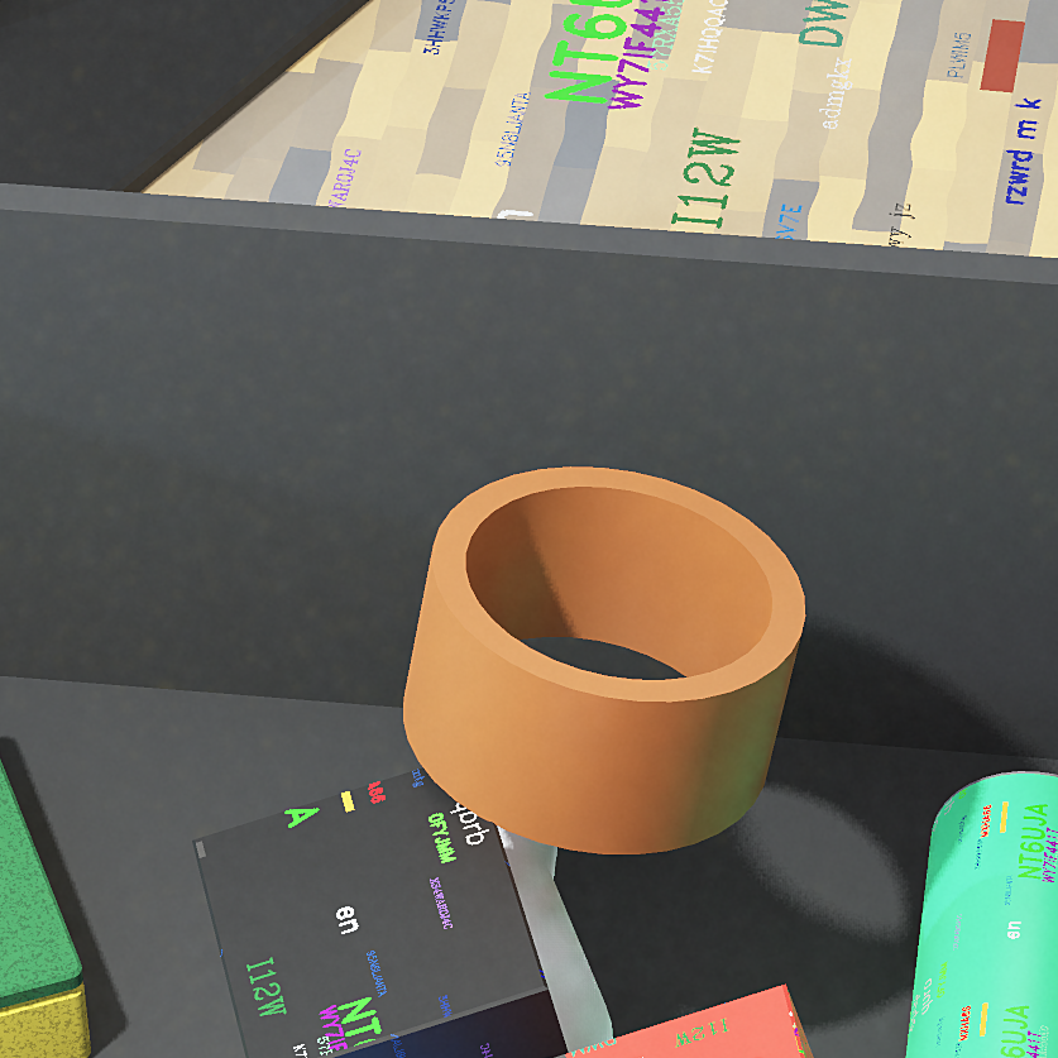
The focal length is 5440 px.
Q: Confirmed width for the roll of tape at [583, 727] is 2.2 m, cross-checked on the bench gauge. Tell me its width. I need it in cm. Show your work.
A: 2.2 m can't be right, so I'll go by the picture.
Depth ≈ 131.7 cm
Edges: (419, 617), (782, 704)
Size in pixels = √((782 − 419)² + (704 − 617)²) = 373 px
Physical size = depth × size in pixels / focal length = 131.7 × 373 / 5440 = 9.0 cm
